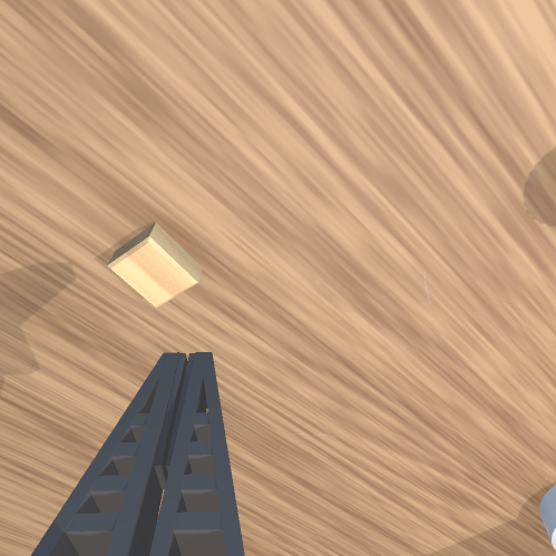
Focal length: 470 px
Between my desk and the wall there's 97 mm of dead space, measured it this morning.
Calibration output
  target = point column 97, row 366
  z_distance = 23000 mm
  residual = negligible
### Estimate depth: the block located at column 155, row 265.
168 mm

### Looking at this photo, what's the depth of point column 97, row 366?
23000 mm can't be right. It looks like about 219 mm.

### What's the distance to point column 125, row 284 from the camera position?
189 mm

